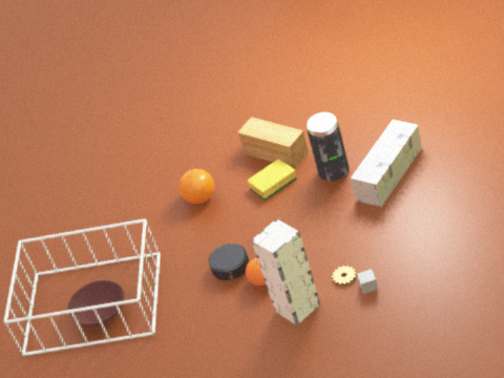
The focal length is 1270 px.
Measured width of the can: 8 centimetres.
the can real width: 8 centimetres
